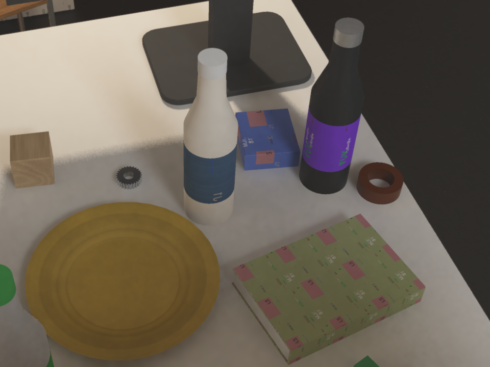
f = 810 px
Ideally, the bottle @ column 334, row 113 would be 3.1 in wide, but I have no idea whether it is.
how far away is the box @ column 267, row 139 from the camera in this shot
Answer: The box @ column 267, row 139 sits about 40.6 in away.
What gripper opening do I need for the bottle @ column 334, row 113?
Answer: I'd estimate 2.3 in.
